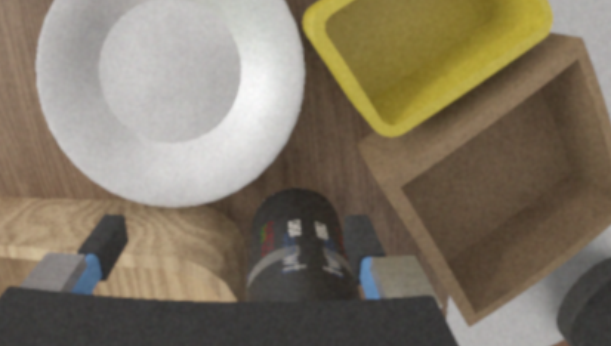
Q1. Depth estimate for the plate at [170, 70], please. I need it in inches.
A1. 8.7

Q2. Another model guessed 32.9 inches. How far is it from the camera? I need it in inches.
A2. 8.7

